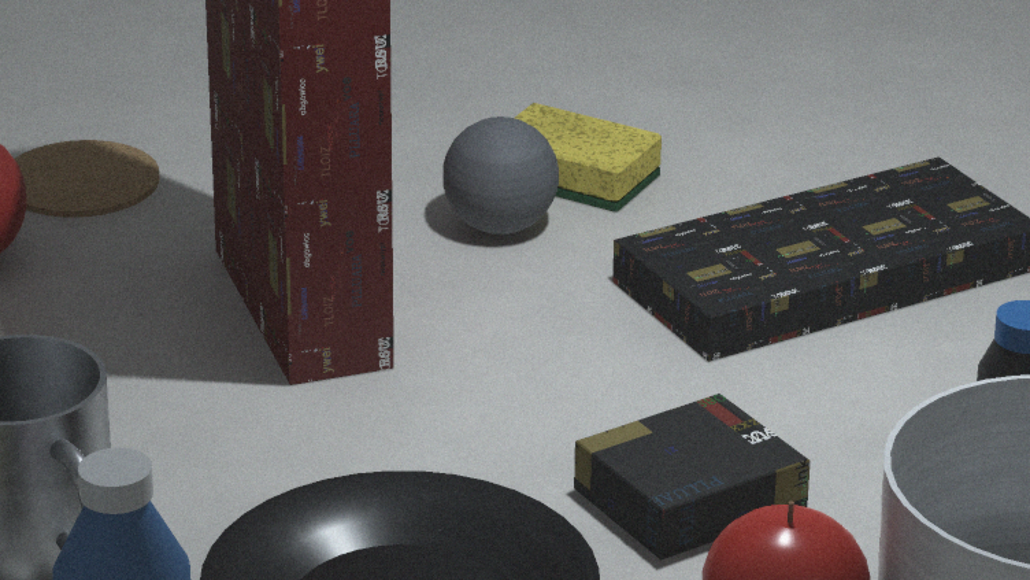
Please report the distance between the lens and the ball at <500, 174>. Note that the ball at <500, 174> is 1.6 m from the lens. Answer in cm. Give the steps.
Distance from the camera ≈ 160.0 cm (given)
There's nothing to calculate: the depth is 160.0 cm.
